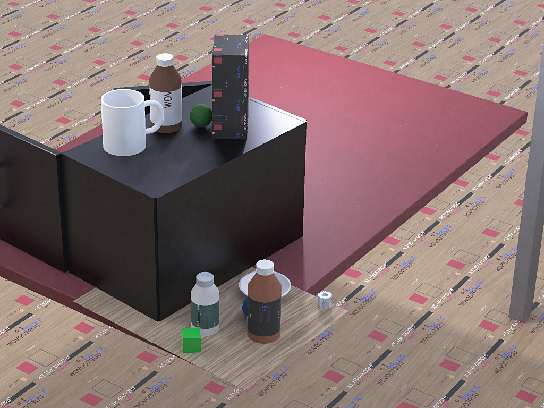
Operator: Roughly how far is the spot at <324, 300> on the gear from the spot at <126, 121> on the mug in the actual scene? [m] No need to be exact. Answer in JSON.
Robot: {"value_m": 0.5}
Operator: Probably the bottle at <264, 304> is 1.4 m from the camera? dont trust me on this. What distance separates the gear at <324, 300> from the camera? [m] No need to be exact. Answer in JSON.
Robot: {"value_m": 2.5}
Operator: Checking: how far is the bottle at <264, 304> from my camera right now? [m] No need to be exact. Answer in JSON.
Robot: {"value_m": 2.4}
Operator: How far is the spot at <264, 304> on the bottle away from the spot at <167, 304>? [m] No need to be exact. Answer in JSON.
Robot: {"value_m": 0.2}
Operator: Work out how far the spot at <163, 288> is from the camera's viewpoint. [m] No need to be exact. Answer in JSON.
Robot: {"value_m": 2.4}
